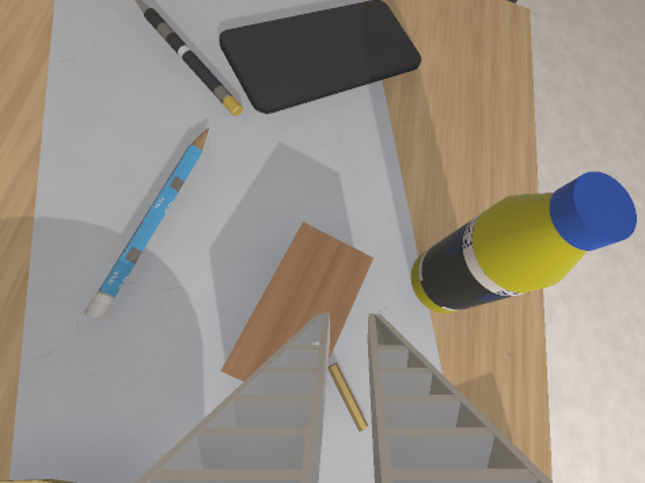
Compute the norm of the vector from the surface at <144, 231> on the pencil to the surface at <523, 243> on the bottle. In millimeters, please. Straight line: 213 mm.
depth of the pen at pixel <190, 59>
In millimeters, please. Its depth is about 280 mm.
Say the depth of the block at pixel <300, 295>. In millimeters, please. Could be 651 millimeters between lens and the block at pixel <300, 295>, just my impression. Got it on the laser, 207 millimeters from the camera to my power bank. It's 211 mm away.
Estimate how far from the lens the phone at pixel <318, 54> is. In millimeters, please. Looks like 303 mm.
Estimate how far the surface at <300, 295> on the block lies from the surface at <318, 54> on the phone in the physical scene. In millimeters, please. Roughly 205 mm in a straight line.
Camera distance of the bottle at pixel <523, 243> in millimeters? Somewhere near 156 mm.
